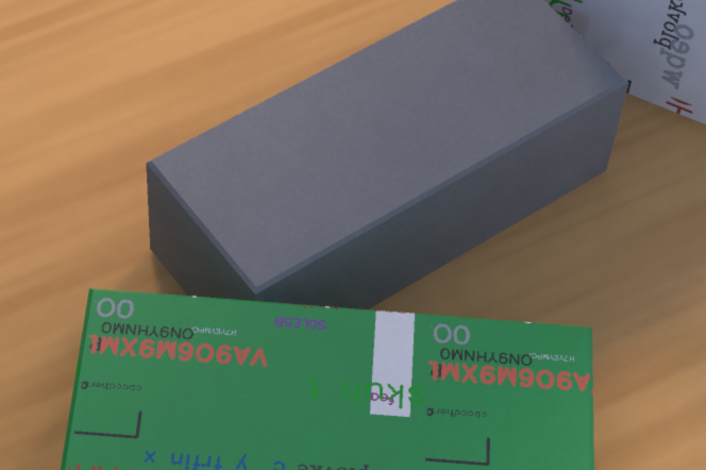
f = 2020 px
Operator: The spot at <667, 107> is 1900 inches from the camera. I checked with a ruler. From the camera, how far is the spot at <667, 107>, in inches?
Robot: Roughly 15.4 inches. The 1900 inches figure must have the wrong number or unit.
